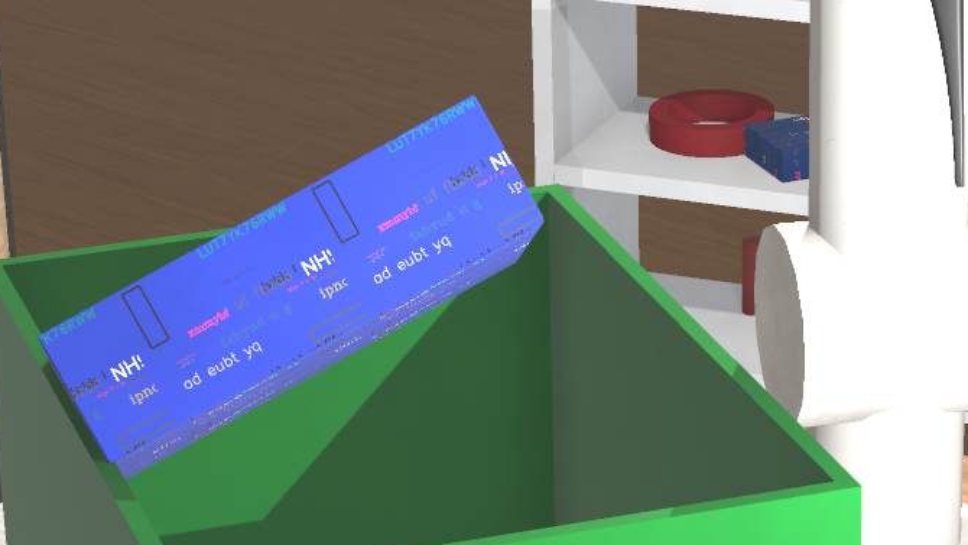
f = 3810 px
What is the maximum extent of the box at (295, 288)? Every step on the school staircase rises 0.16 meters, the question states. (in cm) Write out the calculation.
Depth ~ 165.9 cm
Edge pixels: (78, 410), (515, 167)
Size in the image = sqrt((515 - 78)**2 + (410 - 167)**2) = 500 px
True size = depth * size in the image / focal length = 165.9 * 500 / 3810 = 21.8 cm
